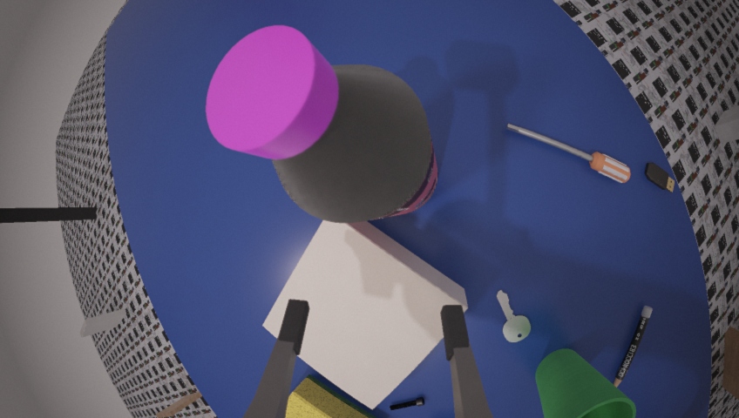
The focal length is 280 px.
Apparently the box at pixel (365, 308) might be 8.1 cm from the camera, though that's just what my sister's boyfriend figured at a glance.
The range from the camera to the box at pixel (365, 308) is 19.5 cm.
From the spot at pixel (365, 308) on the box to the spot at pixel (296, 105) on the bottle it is 17.2 cm.
